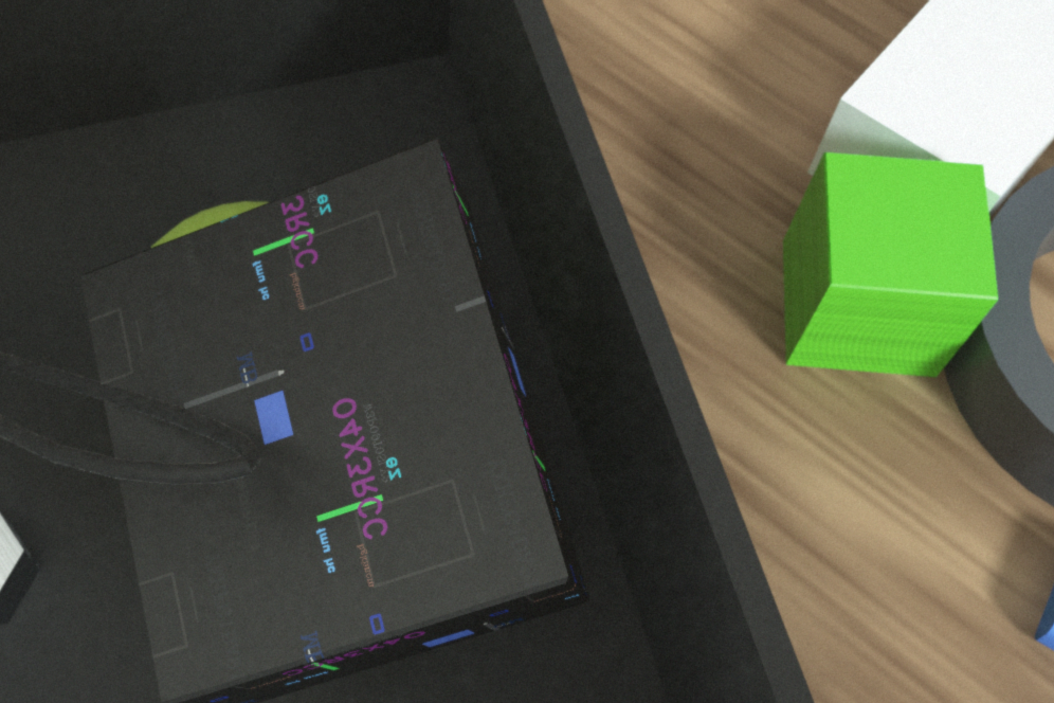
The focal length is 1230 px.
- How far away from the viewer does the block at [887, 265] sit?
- about 29cm
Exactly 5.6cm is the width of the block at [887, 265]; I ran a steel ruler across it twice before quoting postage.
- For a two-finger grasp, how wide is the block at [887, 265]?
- 5.6cm
